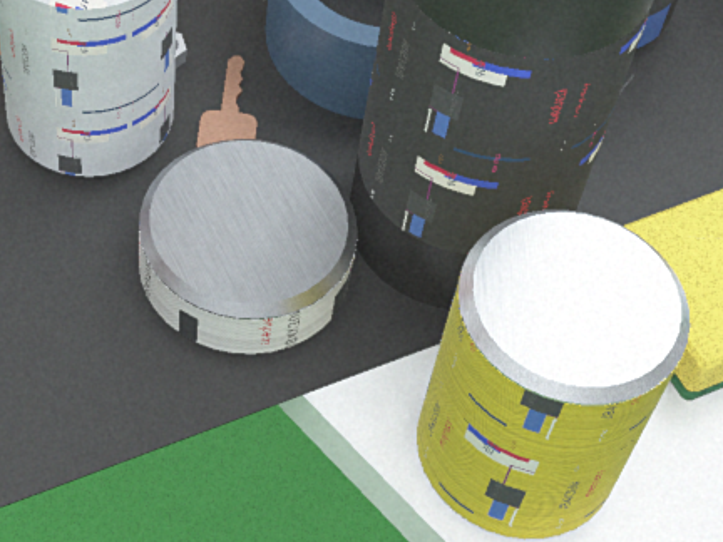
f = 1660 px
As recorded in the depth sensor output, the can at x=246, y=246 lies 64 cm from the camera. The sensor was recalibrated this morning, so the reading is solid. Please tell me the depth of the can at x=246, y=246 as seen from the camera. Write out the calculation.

Distance = 64.0 cm, as given
So the depth is 64.0 cm.
